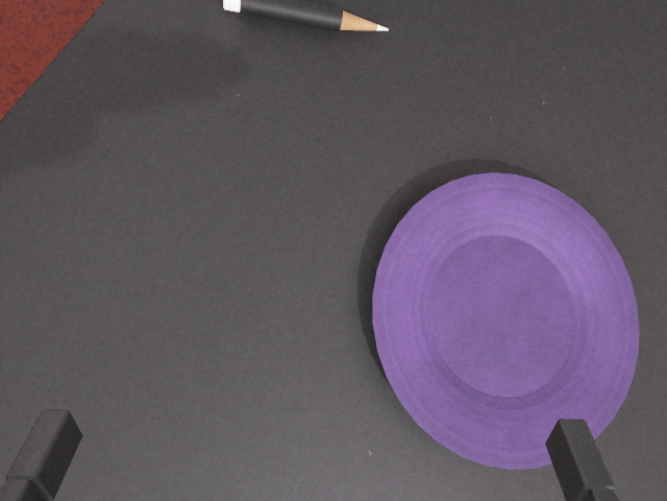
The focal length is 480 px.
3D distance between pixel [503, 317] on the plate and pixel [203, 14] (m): 0.265
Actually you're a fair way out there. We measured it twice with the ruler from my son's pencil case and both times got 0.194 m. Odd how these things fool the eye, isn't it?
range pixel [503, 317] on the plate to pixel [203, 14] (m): 0.194
